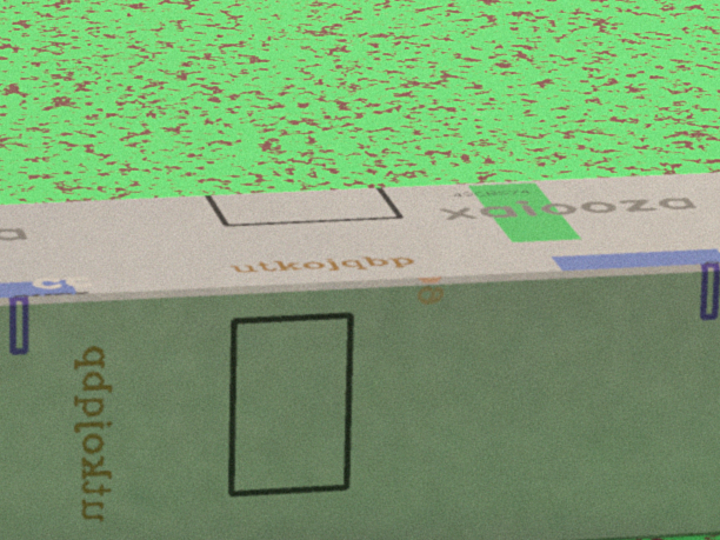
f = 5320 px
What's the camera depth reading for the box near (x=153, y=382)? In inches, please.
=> 27.8 in
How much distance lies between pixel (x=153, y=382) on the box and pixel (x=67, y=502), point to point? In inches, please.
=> 0.8 in
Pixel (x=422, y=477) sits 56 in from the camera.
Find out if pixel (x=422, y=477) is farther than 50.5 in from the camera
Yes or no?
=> yes
